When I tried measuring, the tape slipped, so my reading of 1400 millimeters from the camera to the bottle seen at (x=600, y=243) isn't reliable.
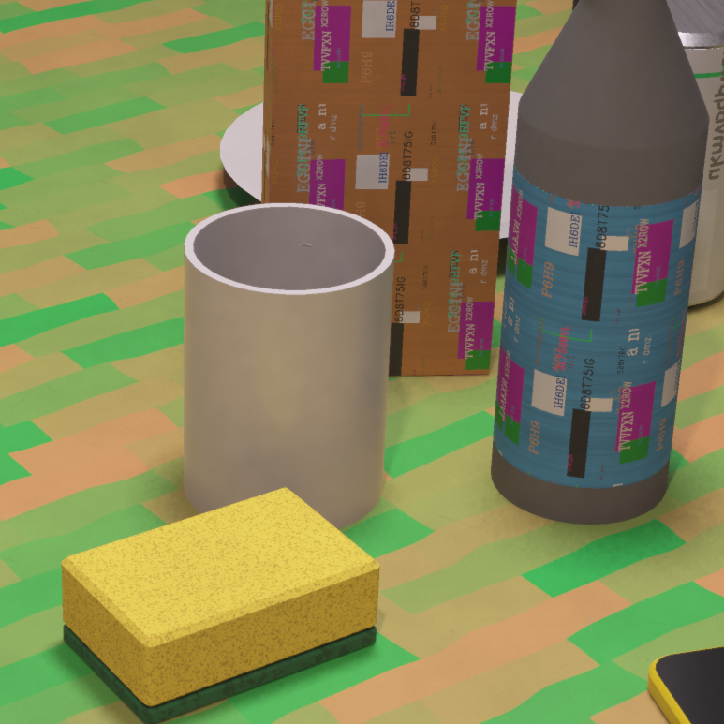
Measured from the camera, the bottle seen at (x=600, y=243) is 788 millimeters away.
